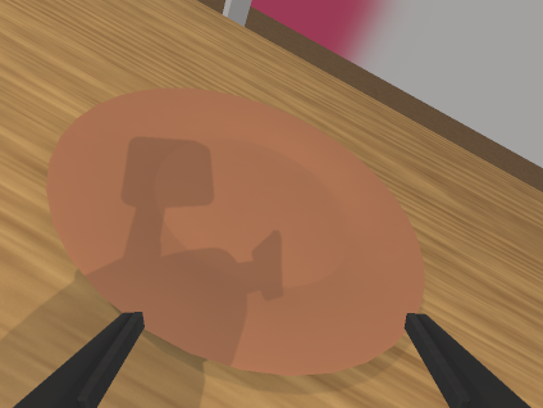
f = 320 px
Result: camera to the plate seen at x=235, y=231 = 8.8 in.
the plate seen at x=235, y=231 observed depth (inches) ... 8.8
